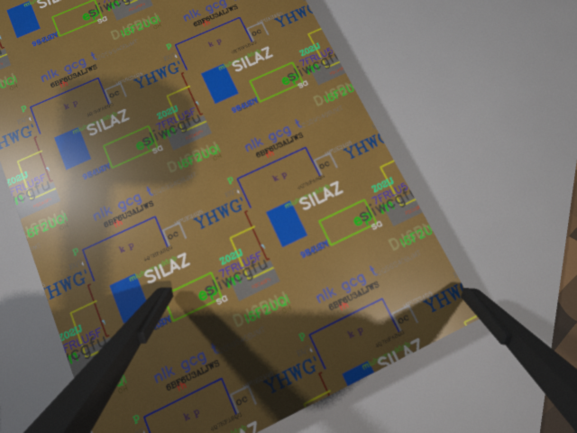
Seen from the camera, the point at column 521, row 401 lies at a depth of 11.9 centimetres.
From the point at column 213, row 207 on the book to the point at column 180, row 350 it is 5.6 centimetres.
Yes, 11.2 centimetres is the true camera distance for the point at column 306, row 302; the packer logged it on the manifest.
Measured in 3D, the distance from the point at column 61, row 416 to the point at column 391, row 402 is 11.3 centimetres.
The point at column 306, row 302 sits 11.2 centimetres from the camera.
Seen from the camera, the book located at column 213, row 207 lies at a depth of 11.8 centimetres.
